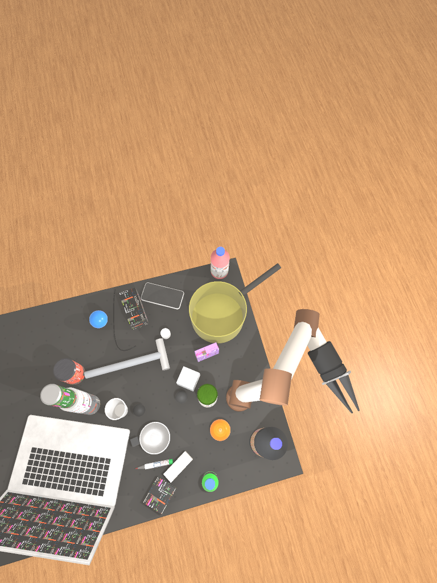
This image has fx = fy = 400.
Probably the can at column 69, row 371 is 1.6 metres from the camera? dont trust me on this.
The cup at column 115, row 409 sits 1.4 metres from the camera.
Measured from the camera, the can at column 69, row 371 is 1.3 metres away.
